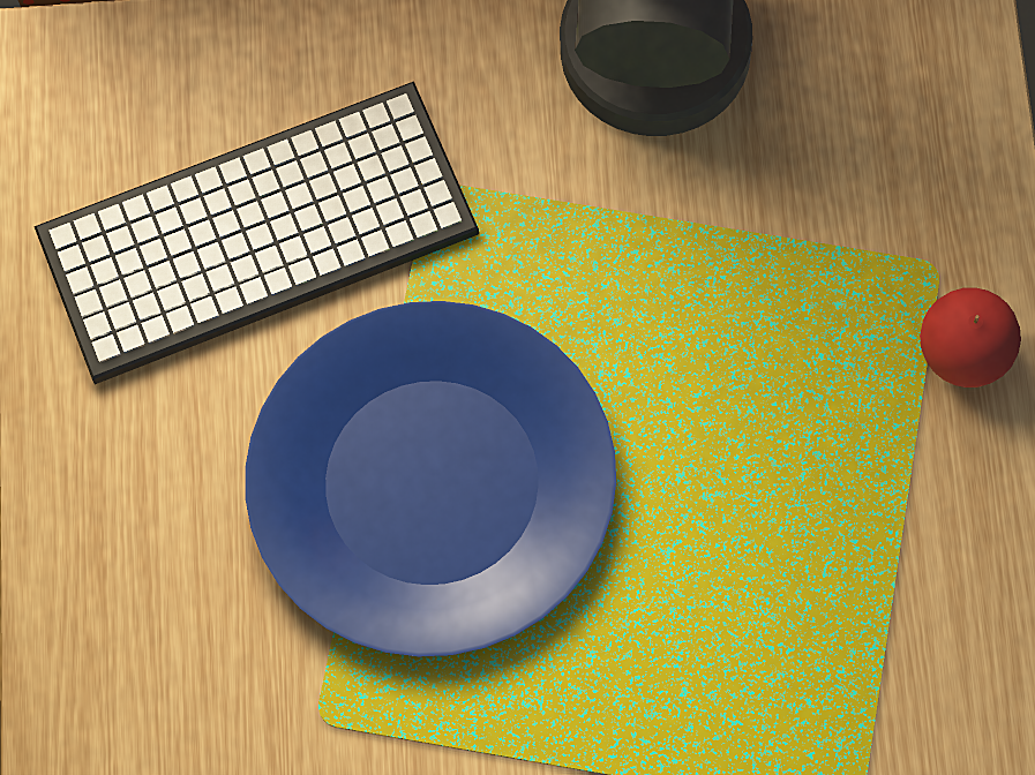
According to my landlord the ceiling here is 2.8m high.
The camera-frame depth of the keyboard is 2.11m.
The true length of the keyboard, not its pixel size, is 0.3m.
